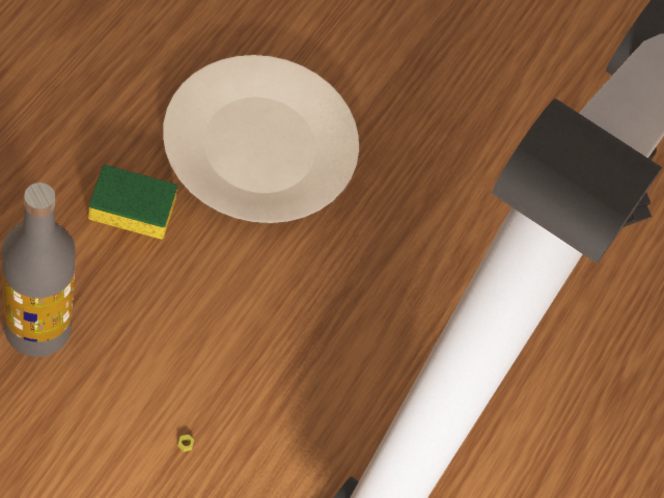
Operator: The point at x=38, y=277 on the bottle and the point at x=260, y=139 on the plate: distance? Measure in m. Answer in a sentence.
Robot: Taking depth into account, the point at x=38, y=277 on the bottle and the point at x=260, y=139 on the plate are 0.44 m apart.
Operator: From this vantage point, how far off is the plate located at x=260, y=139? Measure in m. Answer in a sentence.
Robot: The distance between the lens and the plate located at x=260, y=139 is 2.06 m.
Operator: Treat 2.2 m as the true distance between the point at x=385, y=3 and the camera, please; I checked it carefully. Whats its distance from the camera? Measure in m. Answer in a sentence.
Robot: The range from the camera to the point at x=385, y=3 is 2.2 m.
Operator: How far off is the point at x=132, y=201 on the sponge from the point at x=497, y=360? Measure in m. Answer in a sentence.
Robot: Going straight from the point at x=132, y=201 on the sponge to the point at x=497, y=360 covers 0.7 m.
